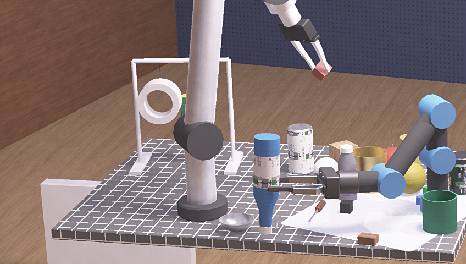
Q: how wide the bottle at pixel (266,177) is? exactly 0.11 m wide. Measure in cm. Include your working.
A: True size = 11.0 cm (your figure)
No estimate is needed, so the answer is 11.0 cm.
